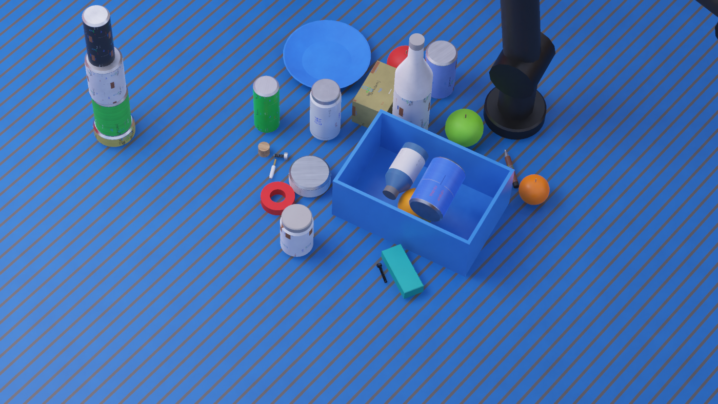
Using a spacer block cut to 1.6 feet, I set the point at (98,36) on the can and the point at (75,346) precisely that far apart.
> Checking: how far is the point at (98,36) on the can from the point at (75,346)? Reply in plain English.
In the real scene, the point at (98,36) on the can and the point at (75,346) are separated by 1.6 feet, point to point.
